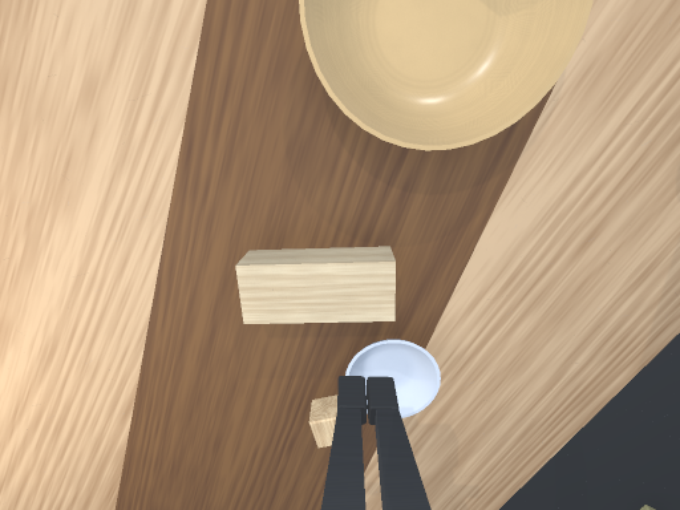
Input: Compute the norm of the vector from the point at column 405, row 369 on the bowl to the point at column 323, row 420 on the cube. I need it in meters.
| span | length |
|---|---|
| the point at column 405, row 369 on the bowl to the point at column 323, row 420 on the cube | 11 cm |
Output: 0.11 metres.
